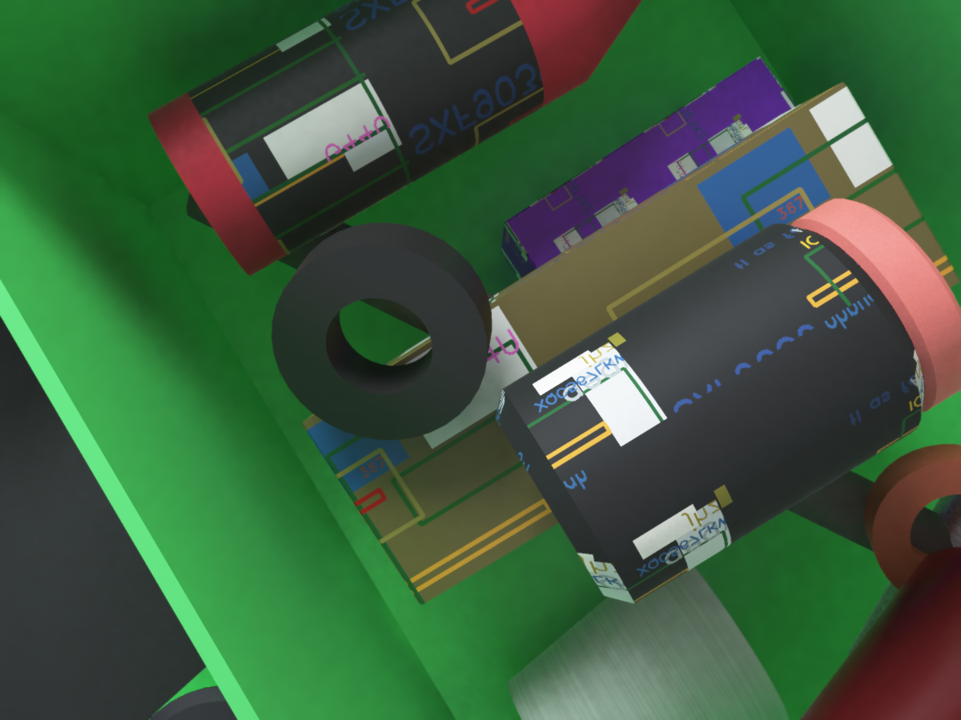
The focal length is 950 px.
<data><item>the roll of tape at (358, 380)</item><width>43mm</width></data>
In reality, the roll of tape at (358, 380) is 43mm wide.
